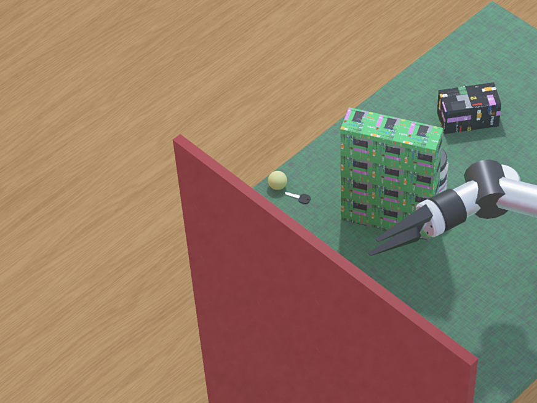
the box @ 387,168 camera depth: 307 cm
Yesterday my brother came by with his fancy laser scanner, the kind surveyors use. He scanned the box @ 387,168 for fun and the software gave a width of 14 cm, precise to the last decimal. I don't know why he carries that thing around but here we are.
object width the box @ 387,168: 14 cm
